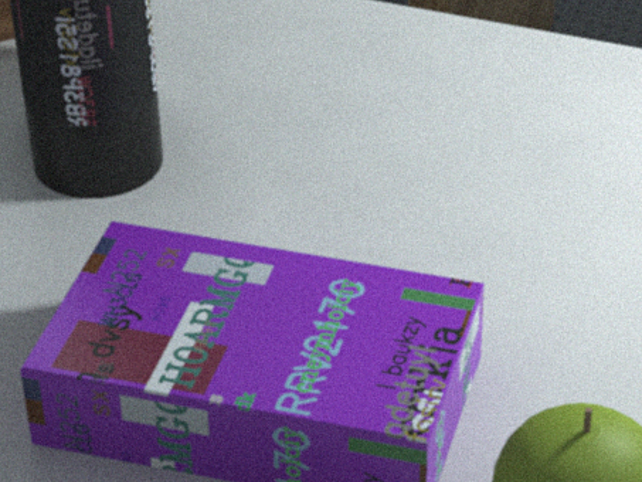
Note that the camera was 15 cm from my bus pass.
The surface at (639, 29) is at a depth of 273 cm.
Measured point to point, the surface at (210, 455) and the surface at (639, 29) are 209 cm apart.
